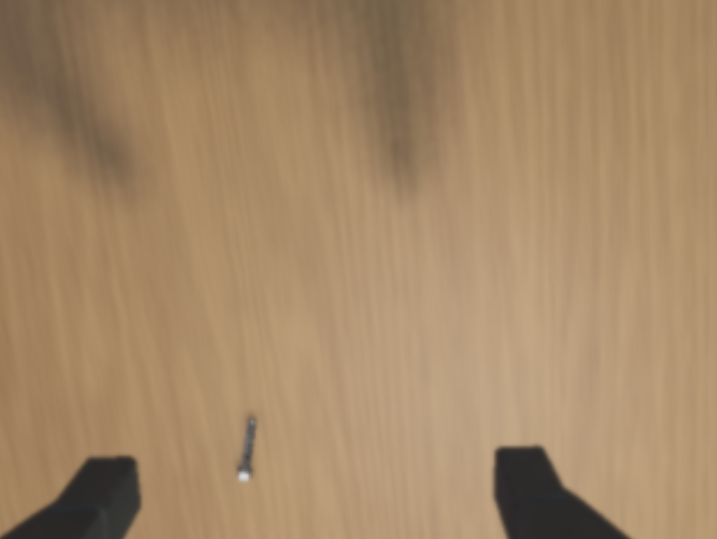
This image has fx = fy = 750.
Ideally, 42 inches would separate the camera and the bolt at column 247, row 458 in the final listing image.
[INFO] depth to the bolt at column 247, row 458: 9 inches.
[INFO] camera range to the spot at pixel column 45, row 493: 9 inches.
